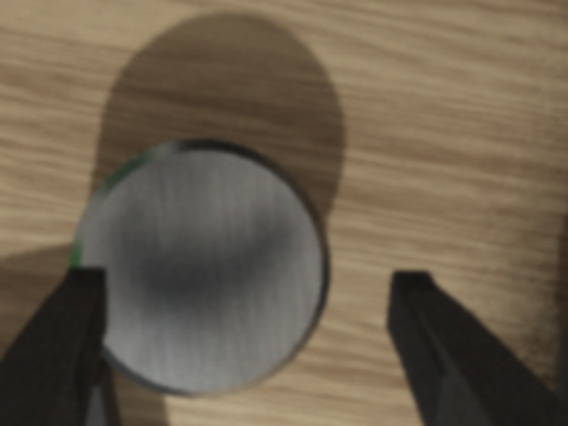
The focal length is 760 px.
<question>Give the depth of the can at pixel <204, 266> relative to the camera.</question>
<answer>The depth is 24.1 centimetres.</answer>
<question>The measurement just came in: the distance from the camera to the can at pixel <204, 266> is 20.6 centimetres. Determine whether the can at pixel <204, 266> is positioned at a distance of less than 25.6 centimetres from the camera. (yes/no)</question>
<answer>Yes.</answer>
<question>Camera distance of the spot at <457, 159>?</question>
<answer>That's 24.6 centimetres.</answer>
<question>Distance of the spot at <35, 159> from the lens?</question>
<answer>The depth is 22.5 centimetres.</answer>
